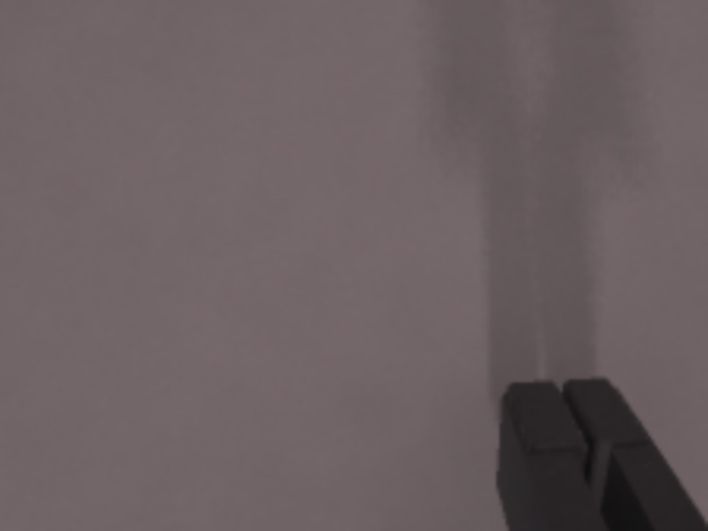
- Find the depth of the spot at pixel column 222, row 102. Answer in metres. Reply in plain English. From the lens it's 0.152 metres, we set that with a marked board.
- The depth of the spot at pixel column 222, row 102 is 0.152 metres.
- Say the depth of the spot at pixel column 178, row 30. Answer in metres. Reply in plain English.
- The distance from the camera to the spot at pixel column 178, row 30 is 0.16 metres.
